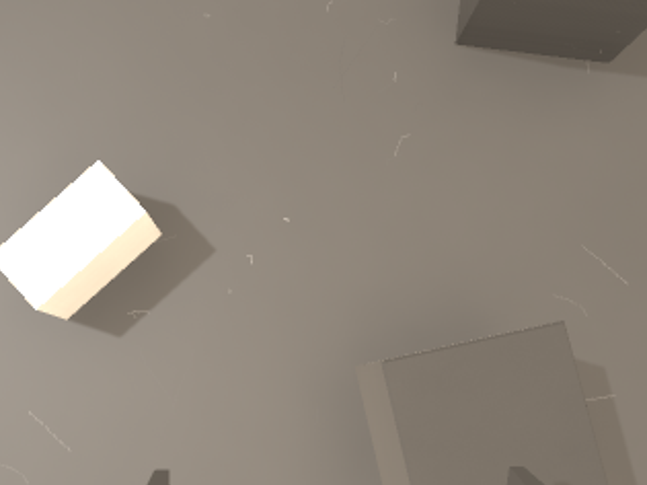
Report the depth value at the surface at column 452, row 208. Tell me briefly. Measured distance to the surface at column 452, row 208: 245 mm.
245 mm.

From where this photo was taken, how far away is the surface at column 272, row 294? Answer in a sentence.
The depth is 231 mm.

